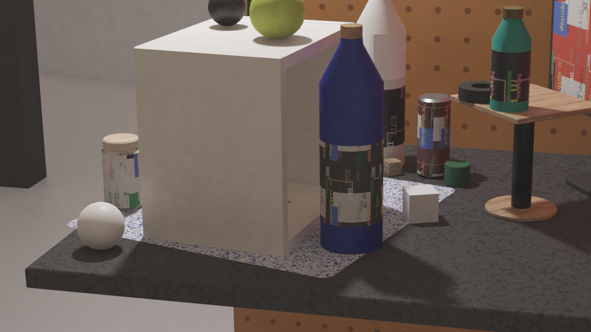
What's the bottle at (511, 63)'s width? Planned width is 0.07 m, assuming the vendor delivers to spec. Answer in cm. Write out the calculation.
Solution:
Depth ≈ 170.4 cm
Opposite edges: (491, 58), (530, 60)
Size in pixels = √((530 − 491)² + (60 − 58)²) = 39 px
Focal length ≈ 1210 px
True size = depth × size in pixels ÷ focal length = 170.4 × 39 ÷ 1210 = 5.5 cm
